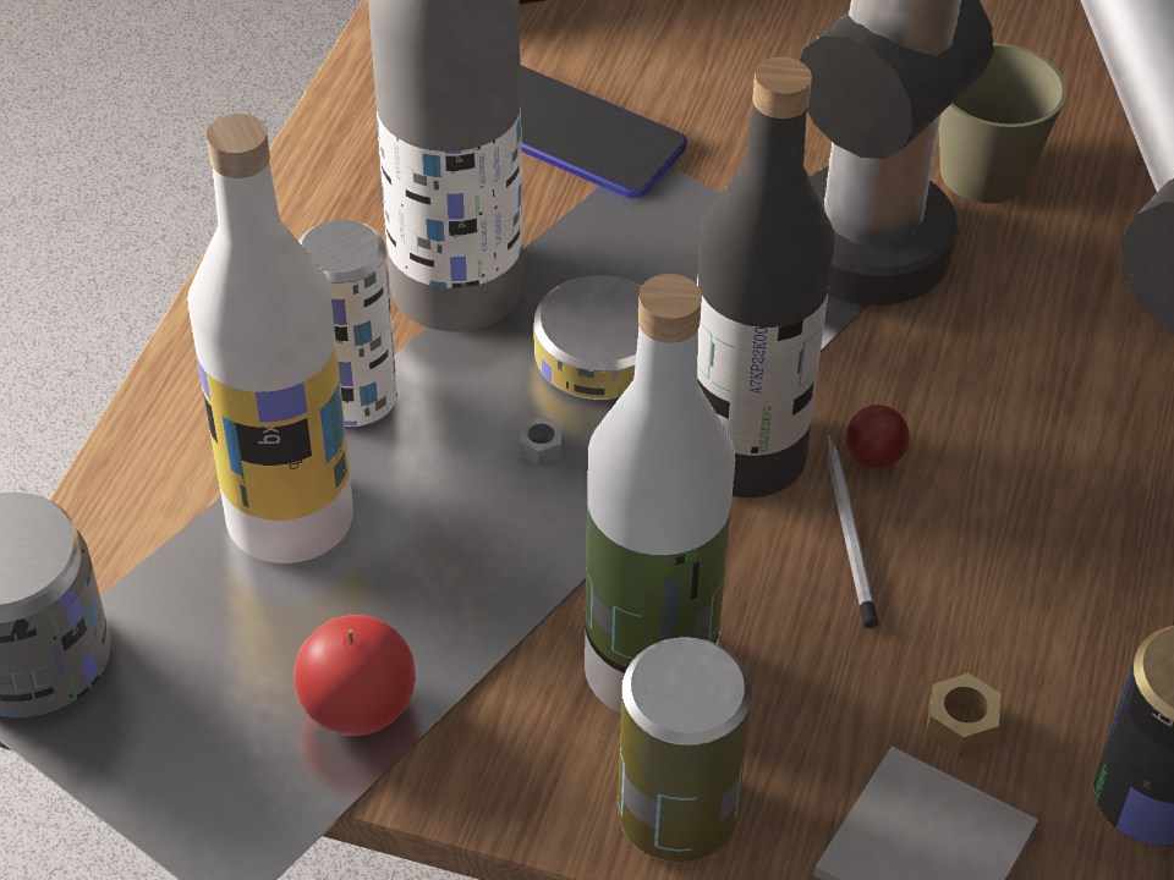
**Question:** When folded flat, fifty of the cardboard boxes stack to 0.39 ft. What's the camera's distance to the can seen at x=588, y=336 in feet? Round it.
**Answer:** 5 ft

